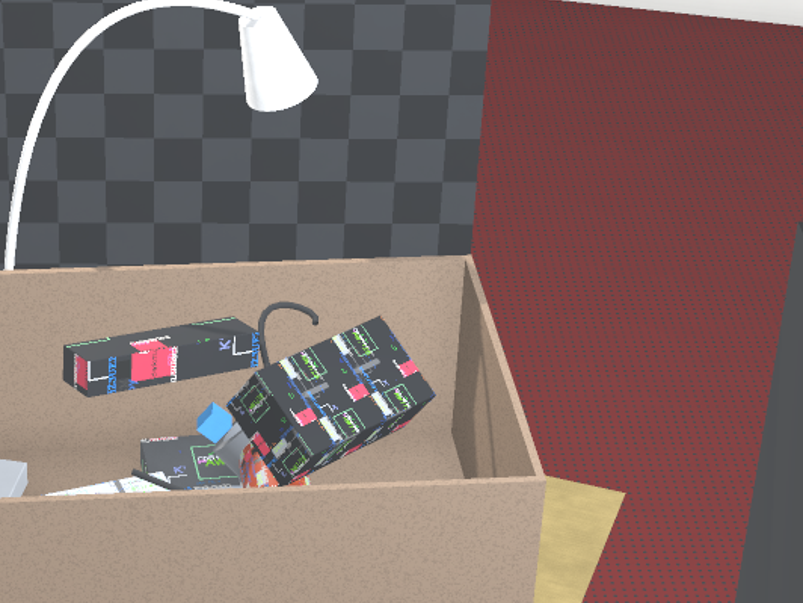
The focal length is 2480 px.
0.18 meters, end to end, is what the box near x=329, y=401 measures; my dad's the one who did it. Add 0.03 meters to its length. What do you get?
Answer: That would be 0.21 meters.
